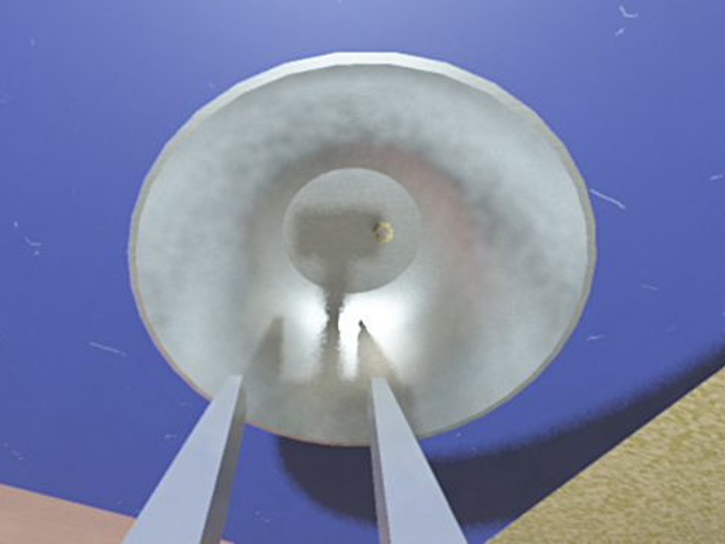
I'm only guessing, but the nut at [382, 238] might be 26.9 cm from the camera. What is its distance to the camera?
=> Roughly 22.7 cm.
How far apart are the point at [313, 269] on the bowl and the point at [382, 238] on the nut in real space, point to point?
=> Close to 4.5 cm.
